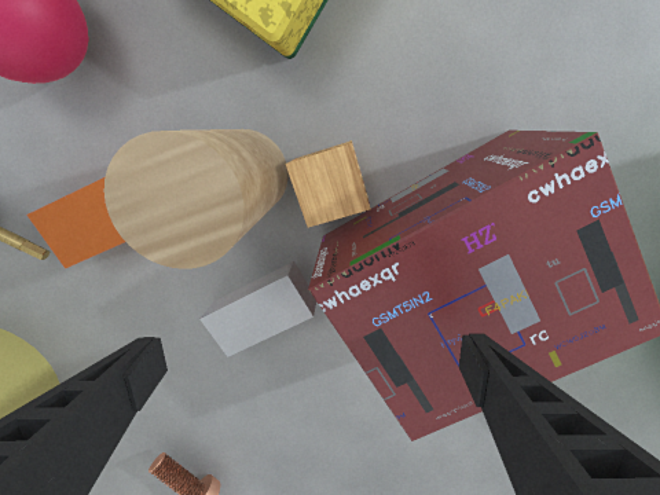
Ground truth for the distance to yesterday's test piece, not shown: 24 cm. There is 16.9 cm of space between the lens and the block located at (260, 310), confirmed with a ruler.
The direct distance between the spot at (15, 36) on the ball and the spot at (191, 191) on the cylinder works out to 8.6 cm.
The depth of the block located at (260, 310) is 16.9 cm.
